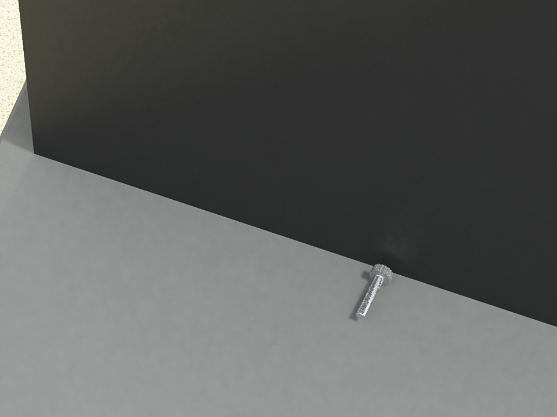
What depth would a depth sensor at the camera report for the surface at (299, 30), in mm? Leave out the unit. 667
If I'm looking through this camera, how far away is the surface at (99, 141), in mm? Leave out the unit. 746
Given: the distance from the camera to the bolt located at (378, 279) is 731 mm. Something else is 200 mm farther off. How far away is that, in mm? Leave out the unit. 931
